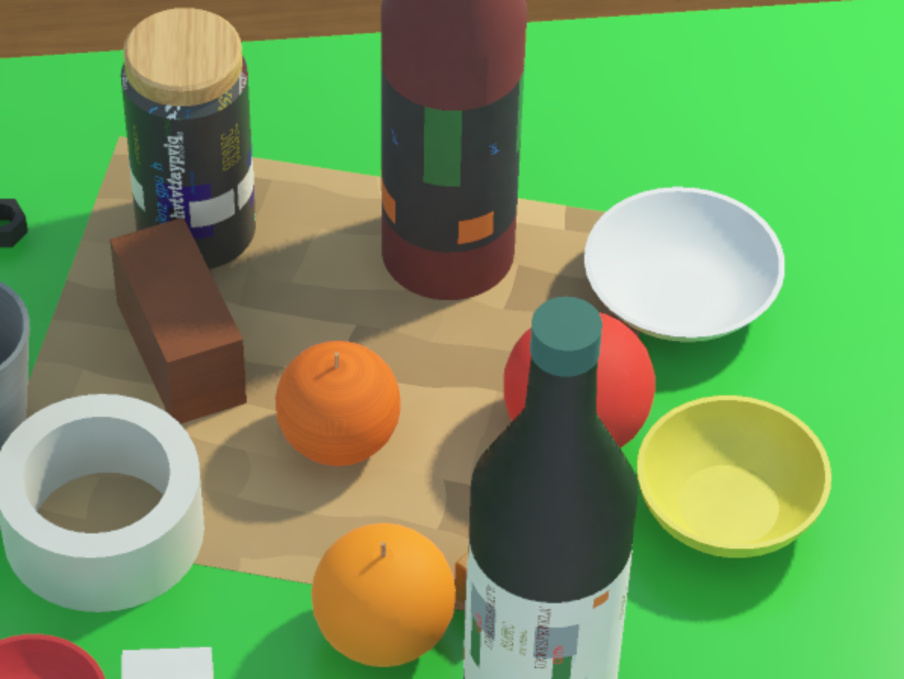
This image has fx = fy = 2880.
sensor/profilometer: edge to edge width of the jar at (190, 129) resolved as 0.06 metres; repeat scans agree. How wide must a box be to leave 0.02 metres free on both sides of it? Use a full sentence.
That comes to 0.1 metres.

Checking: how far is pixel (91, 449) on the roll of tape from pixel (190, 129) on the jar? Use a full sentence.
The 3D distance between pixel (91, 449) on the roll of tape and pixel (190, 129) on the jar comes to 0.16 metres.

